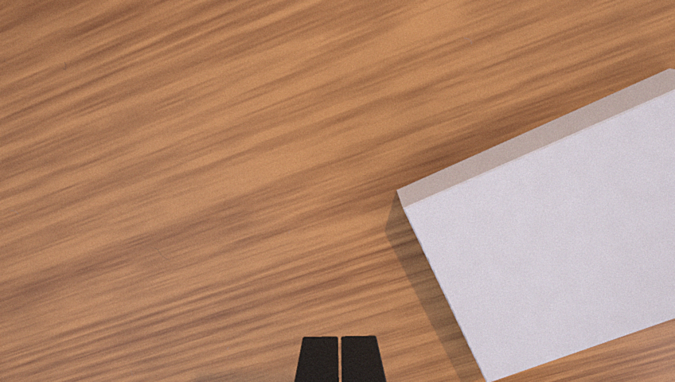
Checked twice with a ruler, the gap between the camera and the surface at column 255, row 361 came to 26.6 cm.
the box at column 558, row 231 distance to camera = 20.3 cm
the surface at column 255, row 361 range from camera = 26.6 cm
